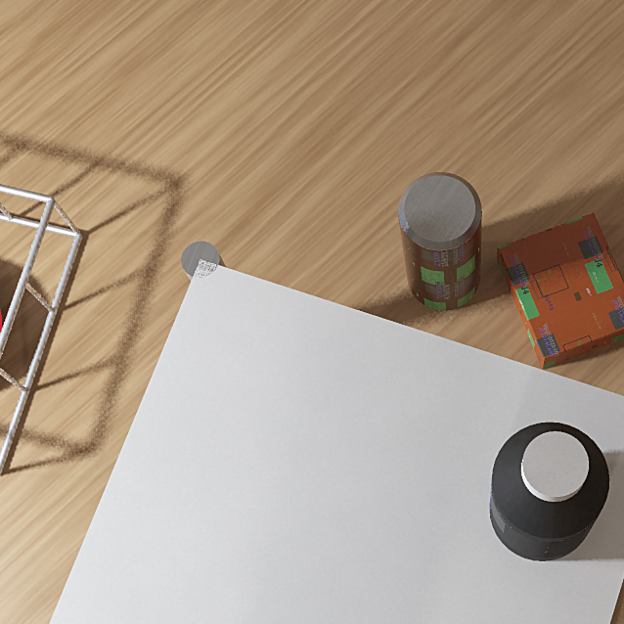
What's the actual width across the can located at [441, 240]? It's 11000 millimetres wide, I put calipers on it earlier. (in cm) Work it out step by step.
11000 millimetres can't be right, so I'll go by the picture.
Depth ≈ 86.2 cm
Opposite edges: (402, 241), (480, 241)
Apparent size = 480 − 402 = 78 px
Focal length ≈ 1360 px
Real size = depth × apparent size / focal length = 86.2 × 78 / 1360 = 4.9 cm
